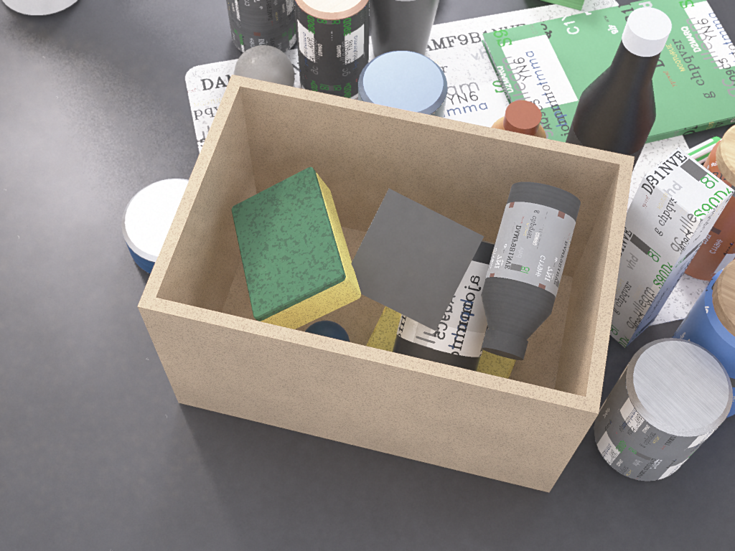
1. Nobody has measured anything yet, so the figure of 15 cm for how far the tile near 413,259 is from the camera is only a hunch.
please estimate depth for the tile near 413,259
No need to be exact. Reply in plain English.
Relative to the camera, the tile near 413,259 sits at a depth of 69 cm.
